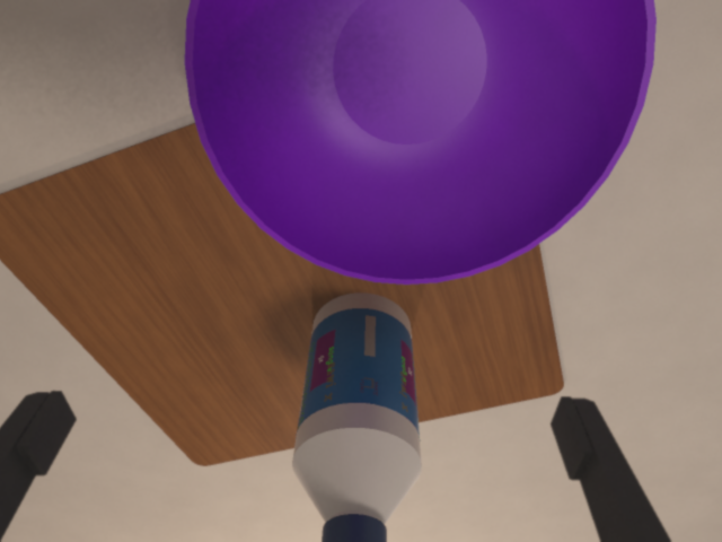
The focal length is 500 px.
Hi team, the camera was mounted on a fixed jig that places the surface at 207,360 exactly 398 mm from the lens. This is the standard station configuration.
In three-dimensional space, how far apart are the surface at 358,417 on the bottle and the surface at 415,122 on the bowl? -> 163 mm
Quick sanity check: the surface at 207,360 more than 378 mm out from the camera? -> yes
